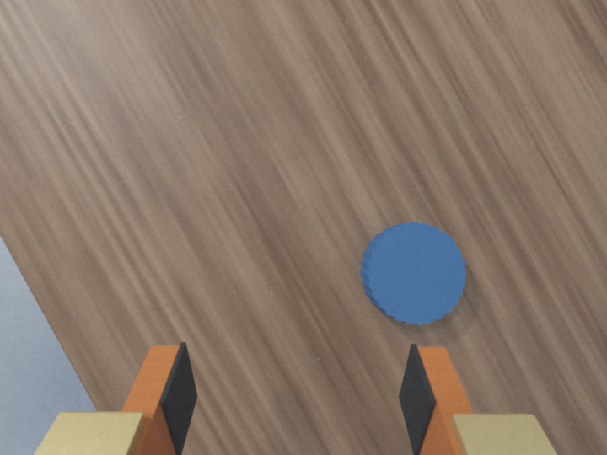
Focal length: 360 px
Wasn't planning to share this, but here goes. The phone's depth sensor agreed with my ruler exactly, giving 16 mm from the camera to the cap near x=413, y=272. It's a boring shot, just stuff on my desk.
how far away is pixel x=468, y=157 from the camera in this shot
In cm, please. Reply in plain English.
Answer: The camera is 18.2 centimetres from pixel x=468, y=157.
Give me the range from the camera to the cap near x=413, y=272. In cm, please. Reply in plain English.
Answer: 16 mm can't be right. It looks like about 16.2 centimetres.
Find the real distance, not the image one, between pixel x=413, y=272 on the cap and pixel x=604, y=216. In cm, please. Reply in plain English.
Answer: ~11.5 centimetres
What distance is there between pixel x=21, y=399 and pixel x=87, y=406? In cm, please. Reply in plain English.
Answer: Close to 14.5 centimetres.
